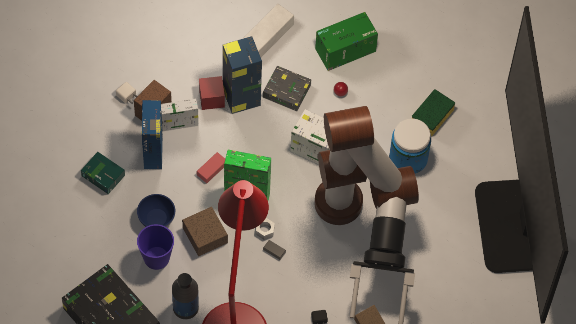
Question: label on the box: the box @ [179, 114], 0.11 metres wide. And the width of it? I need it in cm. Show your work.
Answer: True span = 11.0 cm (given)
No estimate is needed, so the answer is 11.0 cm.
